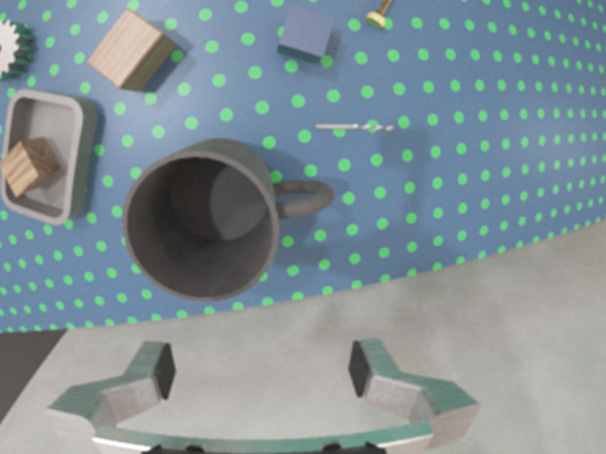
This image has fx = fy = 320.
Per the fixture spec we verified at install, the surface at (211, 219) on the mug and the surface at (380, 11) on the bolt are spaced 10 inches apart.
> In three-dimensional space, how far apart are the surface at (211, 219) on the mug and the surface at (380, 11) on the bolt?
10 inches
